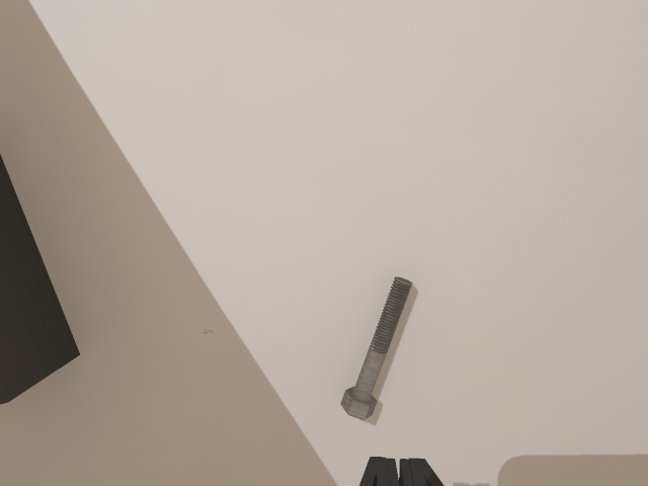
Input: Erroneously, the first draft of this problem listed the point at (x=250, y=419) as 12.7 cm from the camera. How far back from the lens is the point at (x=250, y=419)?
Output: Its depth is about 16 cm.
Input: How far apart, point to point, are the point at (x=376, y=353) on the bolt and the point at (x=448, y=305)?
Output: It's about 2.8 cm.
